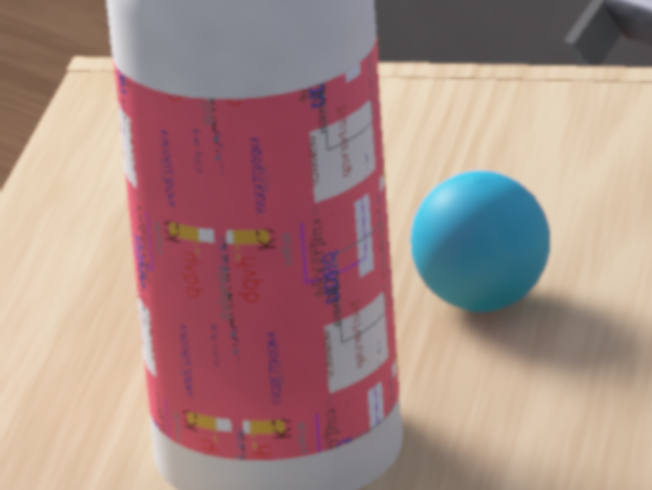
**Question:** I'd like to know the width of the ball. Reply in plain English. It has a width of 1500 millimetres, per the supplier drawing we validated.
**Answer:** That 1500 millimetres doesn't fit this picture. I'd estimate 39 millimetres.

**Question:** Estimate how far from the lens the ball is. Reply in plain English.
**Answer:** About 1024 millimetres from the camera.

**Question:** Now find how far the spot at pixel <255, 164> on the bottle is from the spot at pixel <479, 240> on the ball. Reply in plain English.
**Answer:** About 125 millimetres, straight-line.

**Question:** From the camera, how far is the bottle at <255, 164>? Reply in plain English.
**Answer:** 912 millimetres from the camera.

